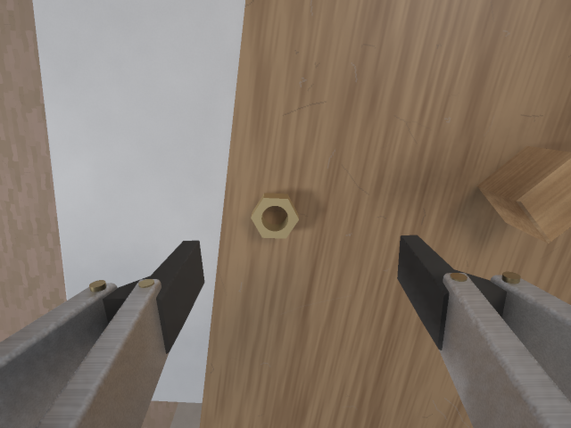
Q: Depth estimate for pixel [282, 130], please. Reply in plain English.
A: Estimated at 21.1 centimetres.
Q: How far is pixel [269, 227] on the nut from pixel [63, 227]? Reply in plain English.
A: Around 13.5 centimetres, point to point.
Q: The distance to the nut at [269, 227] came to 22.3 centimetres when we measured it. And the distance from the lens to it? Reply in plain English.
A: According to the information above, 22.3 centimetres.
